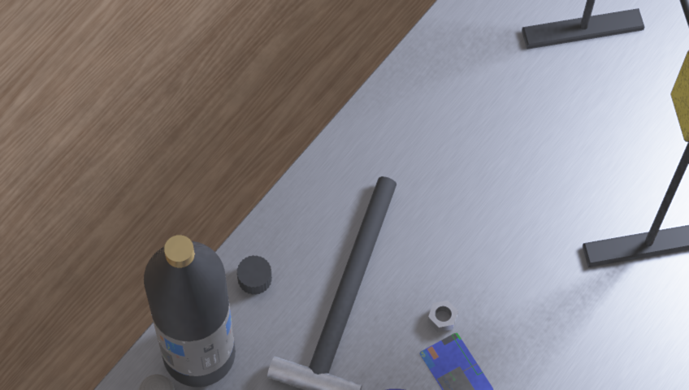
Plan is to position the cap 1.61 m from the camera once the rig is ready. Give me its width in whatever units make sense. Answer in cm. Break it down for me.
Depth ≈ 199.7 cm
Edge pixels: (237, 277), (271, 272)
Size in the image = √((271 - 237)² + (277 - 272)²) = 34 px
Focal length ≈ 1640 px
Actual size = depth × size in the image / focal length = 199.7 × 34 / 1640 = 4.1 cm
